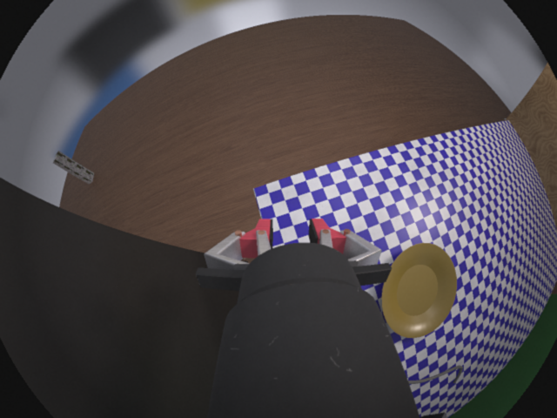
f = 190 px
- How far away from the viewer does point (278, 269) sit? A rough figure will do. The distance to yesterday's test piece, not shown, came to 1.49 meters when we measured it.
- about 0.07 meters
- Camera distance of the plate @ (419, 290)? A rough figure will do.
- about 0.22 meters
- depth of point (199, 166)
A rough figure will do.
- about 1.52 meters
